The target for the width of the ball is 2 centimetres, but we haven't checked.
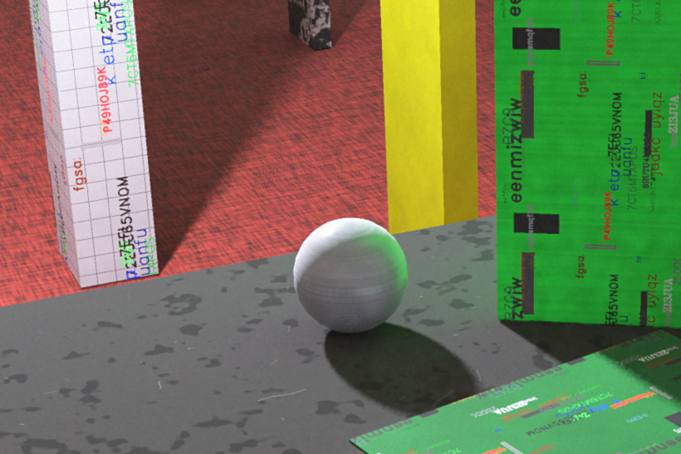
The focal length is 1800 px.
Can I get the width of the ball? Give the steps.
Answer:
Distance ≈ 61.5 cm
Opposite edges: (294, 275), (407, 275)
Size in pixels = 407 - 294 = 113 px
Real size = distance × size in pixels / focal length = 61.5 × 113 / 1800 = 3.9 cm
